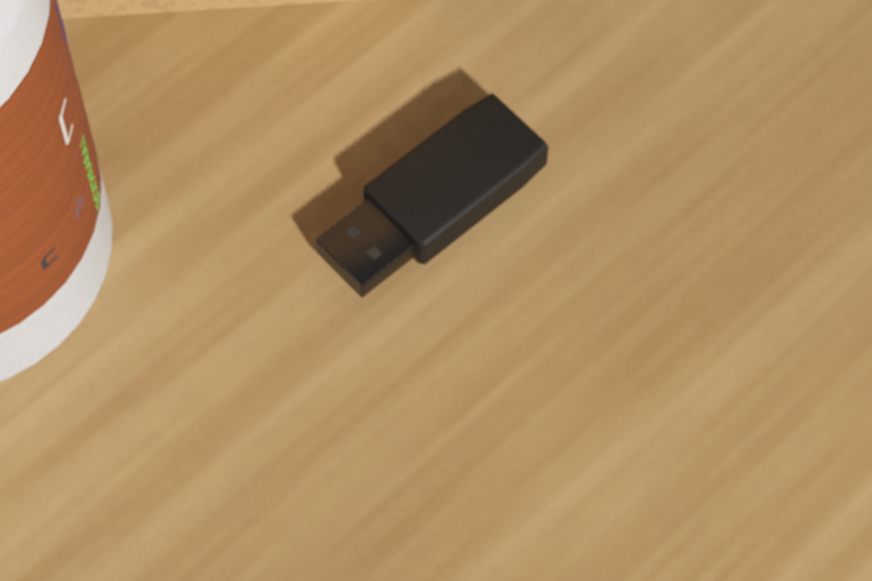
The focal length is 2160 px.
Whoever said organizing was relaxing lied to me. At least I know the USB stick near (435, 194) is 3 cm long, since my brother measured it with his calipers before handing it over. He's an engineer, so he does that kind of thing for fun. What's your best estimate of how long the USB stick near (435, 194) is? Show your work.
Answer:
Physical size: about 3.0 cm (from the question)
No estimate is needed, so the answer is 3.0 cm.
